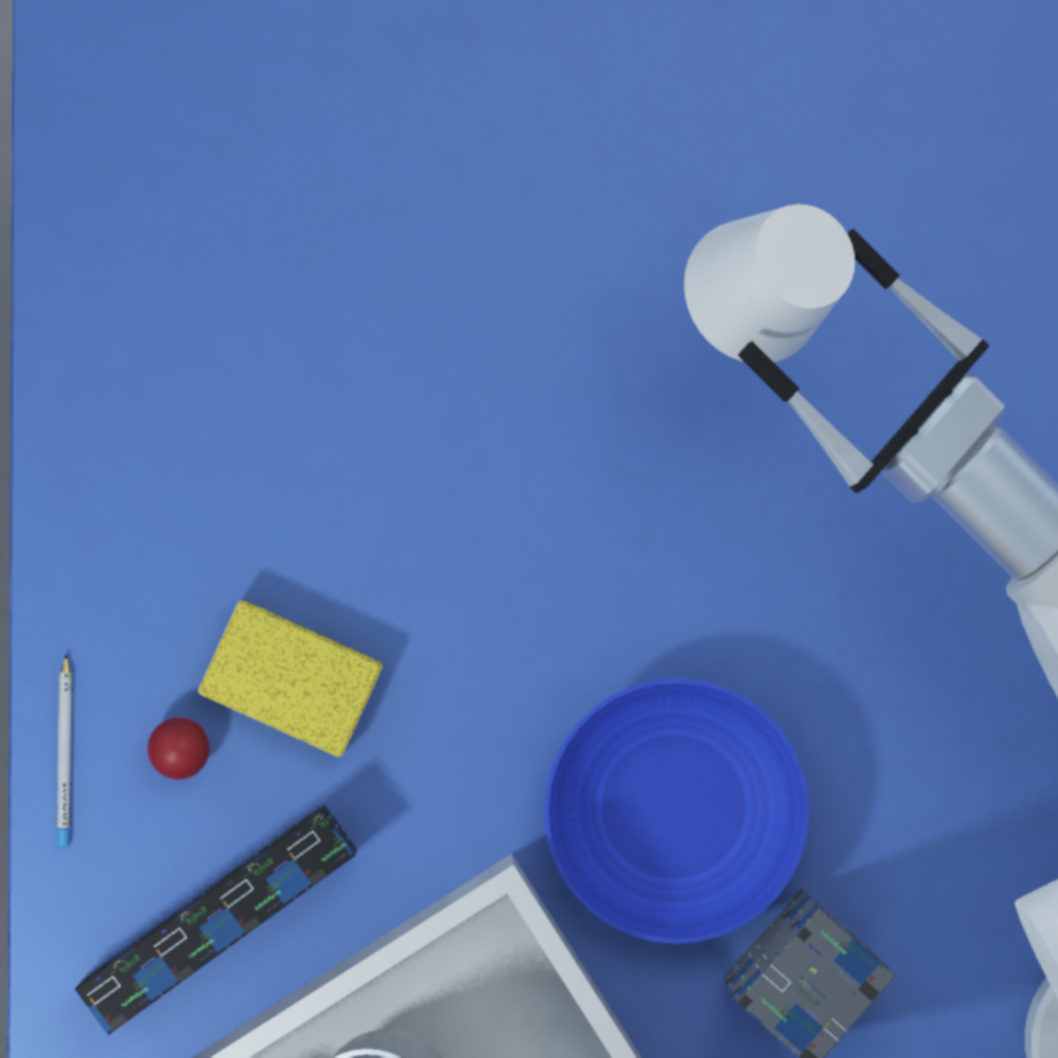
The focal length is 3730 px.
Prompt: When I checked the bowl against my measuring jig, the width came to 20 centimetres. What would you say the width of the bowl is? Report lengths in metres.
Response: 0.2 metres.

